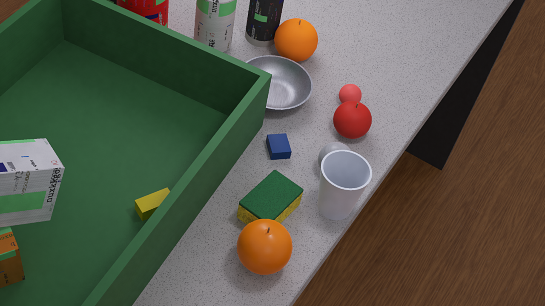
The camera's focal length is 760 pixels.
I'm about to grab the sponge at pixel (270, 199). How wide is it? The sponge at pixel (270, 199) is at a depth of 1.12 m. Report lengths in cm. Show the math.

Depth ≈ 112.0 cm, as given
Endpoints: (255, 187), (284, 218)
Apparent size = sqrt((284 - 255)^2 + (218 - 187)^2) = 42 px
True size = depth * apparent size / focal length = 112.0 * 42 / 760 = 6.2 cm
